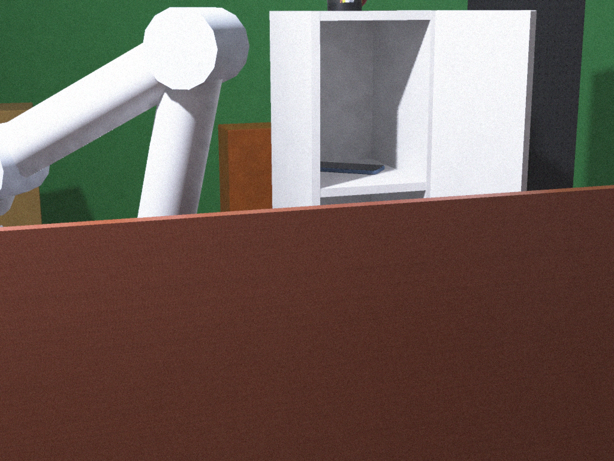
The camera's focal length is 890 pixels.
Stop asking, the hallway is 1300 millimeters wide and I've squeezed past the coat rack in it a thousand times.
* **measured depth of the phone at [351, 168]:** 1757 millimeters.
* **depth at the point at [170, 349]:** 1102 millimeters.
